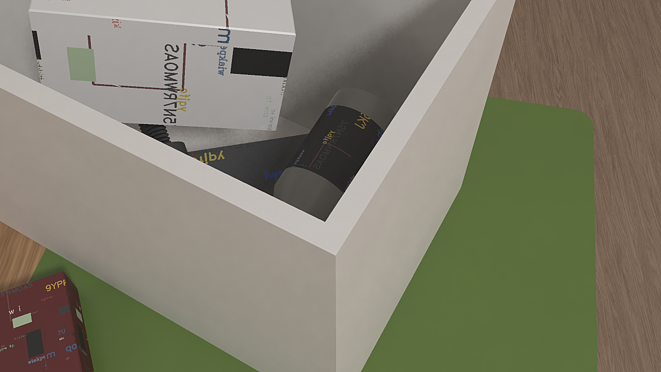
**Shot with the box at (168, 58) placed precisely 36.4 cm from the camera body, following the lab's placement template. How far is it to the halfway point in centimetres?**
It works out to 18.2 cm.

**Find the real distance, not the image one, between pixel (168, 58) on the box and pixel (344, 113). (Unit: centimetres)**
11.2 cm

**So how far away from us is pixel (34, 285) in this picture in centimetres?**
It's 45.6 cm away.

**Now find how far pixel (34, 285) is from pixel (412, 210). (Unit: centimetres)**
It comes to 28.1 cm.

